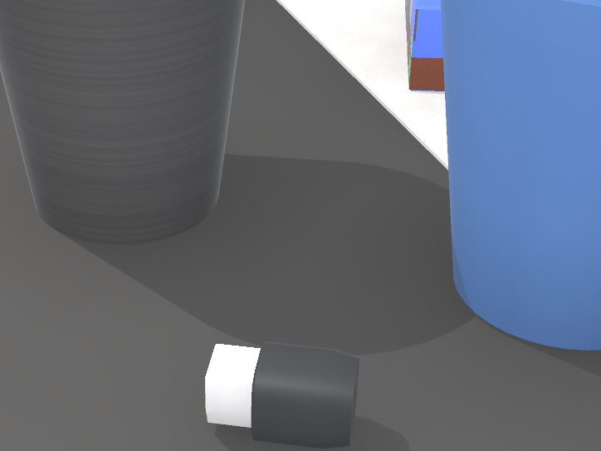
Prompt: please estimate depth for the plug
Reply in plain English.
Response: Close to 0.294 m.

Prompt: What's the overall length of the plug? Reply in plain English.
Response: I'd say 0.034 m.

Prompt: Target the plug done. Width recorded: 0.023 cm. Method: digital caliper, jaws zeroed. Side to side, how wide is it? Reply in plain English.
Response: 0.023 cm can't be right. It looks like about 0.023 m.

